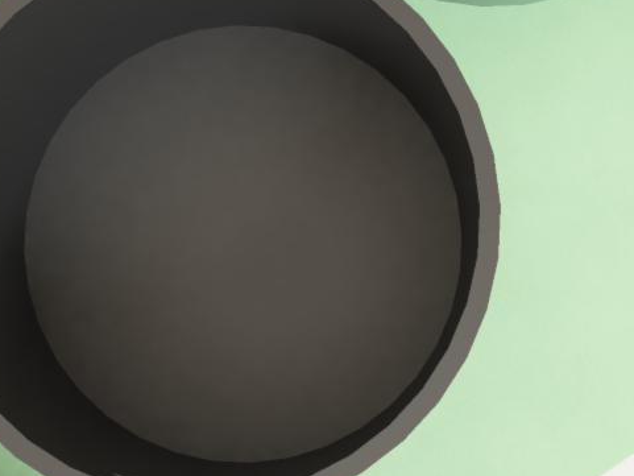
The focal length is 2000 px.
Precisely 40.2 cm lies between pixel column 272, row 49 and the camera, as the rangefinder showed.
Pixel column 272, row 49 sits 40.2 cm from the camera.
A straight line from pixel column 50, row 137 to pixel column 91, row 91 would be 1.2 cm long.
